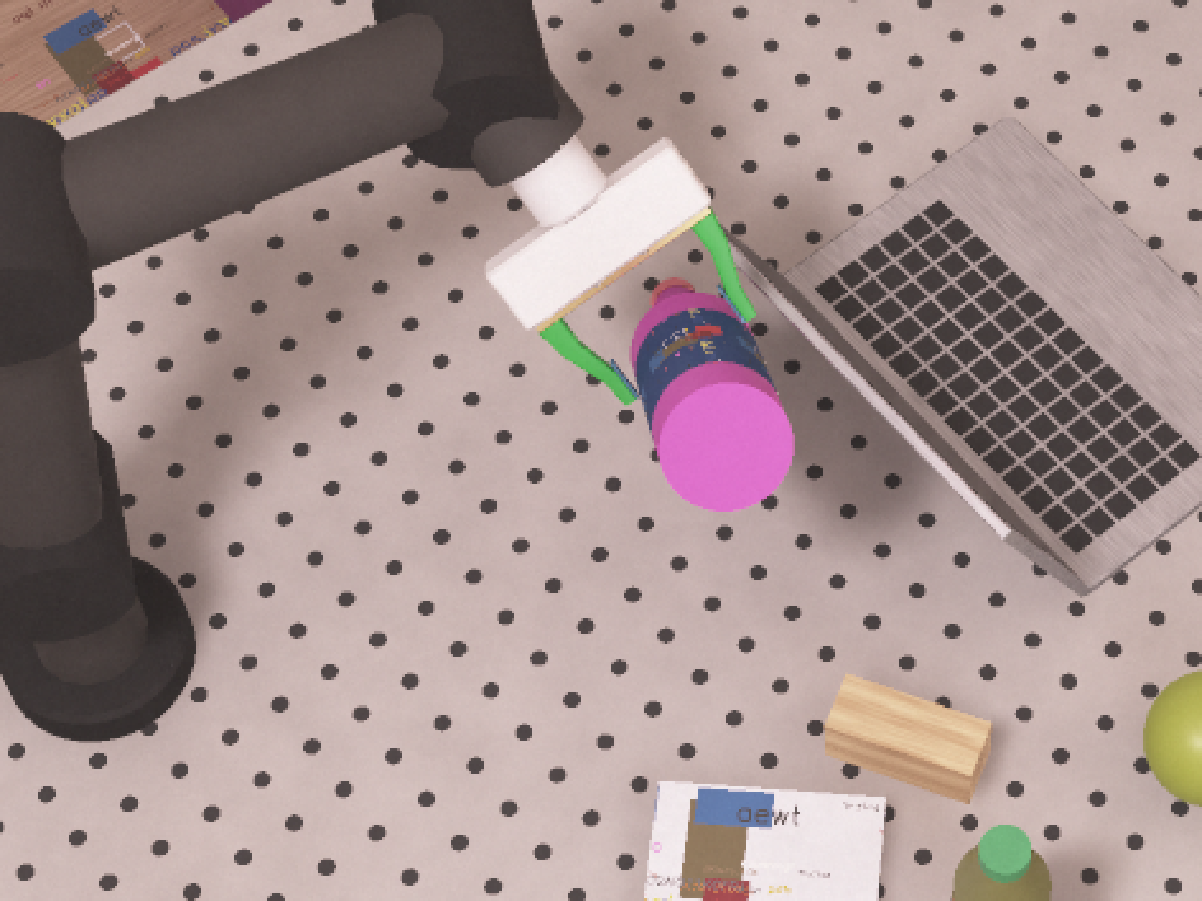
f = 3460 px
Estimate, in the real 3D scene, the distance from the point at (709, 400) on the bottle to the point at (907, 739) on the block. 0.31 m.
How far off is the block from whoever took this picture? 2.12 m.
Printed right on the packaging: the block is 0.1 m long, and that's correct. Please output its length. 0.1 m.
